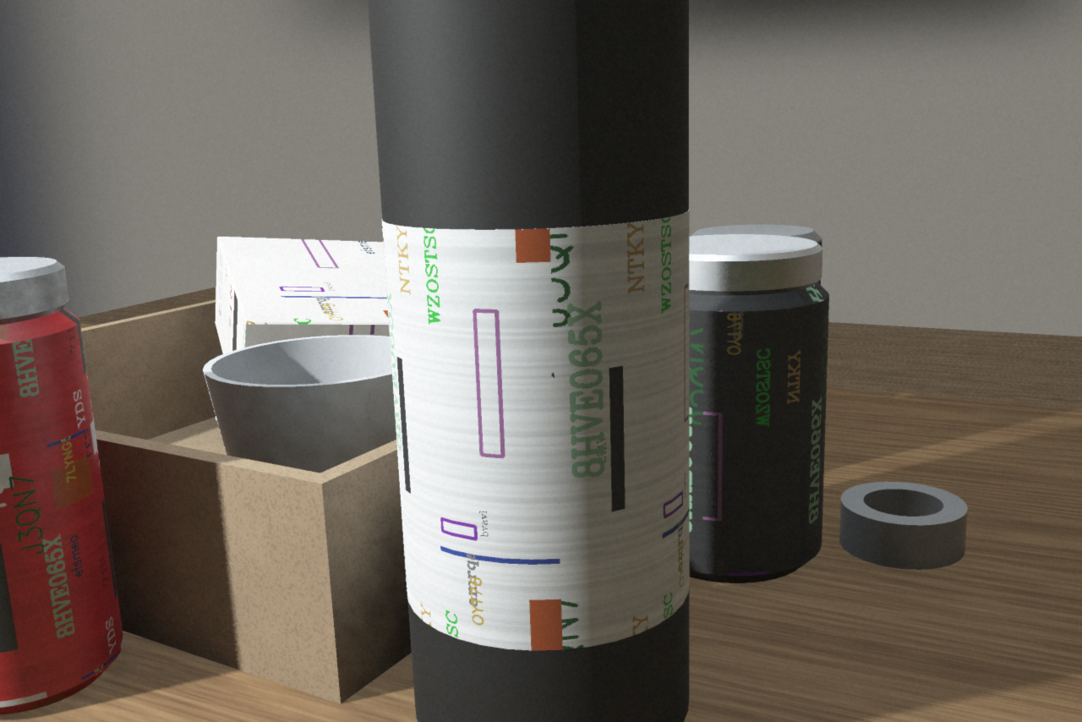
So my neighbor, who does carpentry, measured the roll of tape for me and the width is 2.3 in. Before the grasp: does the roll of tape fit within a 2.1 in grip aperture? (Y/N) N
